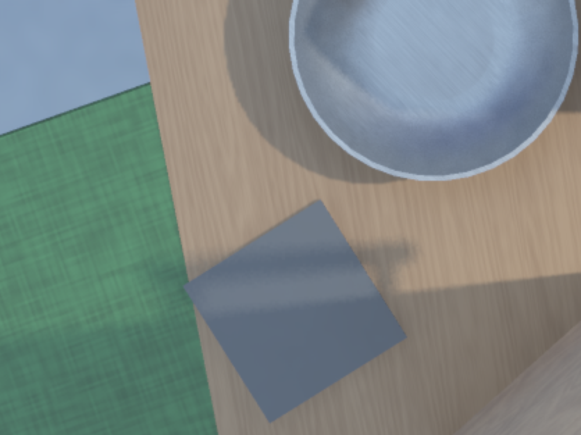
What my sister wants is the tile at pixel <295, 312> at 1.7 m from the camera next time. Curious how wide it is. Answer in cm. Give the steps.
Depth ≈ 144.2 cm
Endpoints: (227, 354), (363, 268)
Span in the image = √((363 − 227)² + (354 − 268)²) = 161 px
Focal length ≈ 2360 px
Physical span = depth × span in the image / focal length = 144.2 × 161 / 2360 = 9.8 cm
